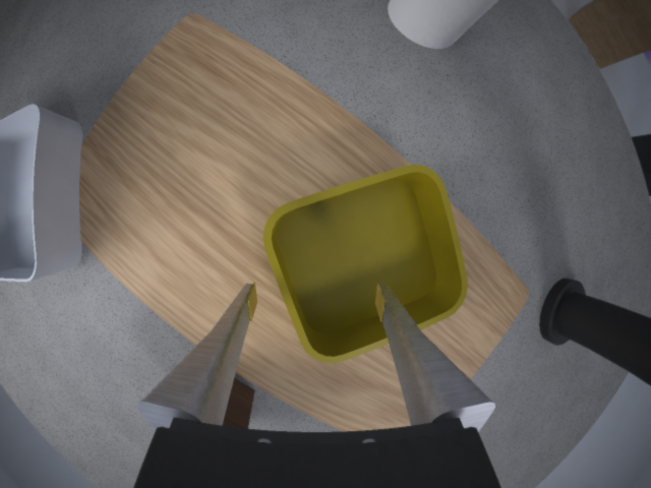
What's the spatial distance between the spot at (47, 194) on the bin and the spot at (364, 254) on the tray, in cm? 29.1
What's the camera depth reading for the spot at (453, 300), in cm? 21.5
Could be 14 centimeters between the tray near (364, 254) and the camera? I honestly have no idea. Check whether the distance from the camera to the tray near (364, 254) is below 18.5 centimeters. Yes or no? no
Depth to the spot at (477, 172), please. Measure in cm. 25.2
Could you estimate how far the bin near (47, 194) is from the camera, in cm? 15.9
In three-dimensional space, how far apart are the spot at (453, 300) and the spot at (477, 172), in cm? 13.3
